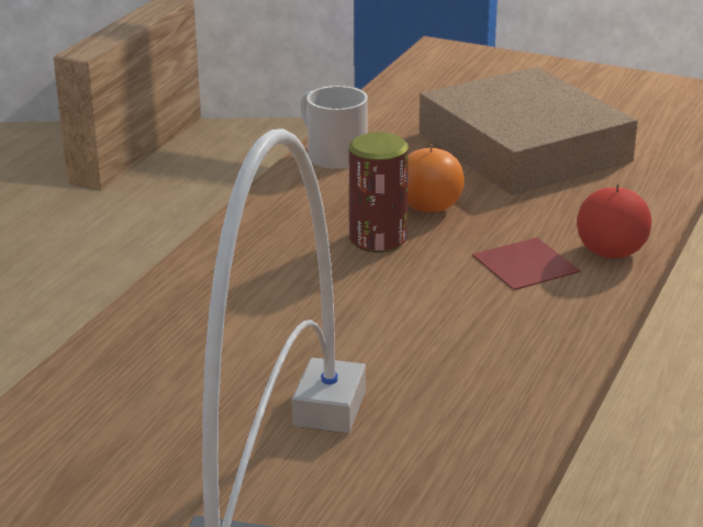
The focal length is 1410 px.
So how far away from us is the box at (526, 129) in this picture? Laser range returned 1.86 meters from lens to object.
1.86 meters
